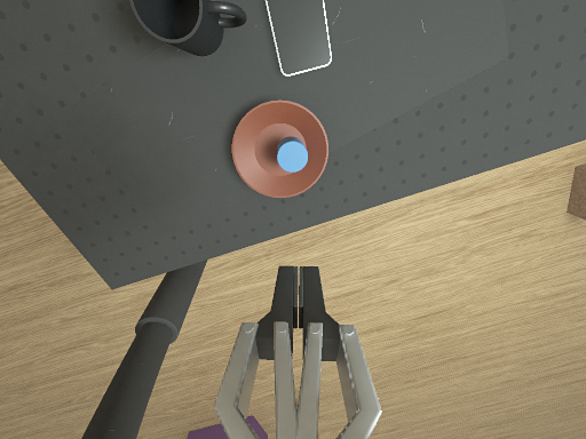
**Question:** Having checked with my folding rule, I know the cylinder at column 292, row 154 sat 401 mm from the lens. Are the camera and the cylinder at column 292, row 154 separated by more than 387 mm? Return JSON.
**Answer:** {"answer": true}

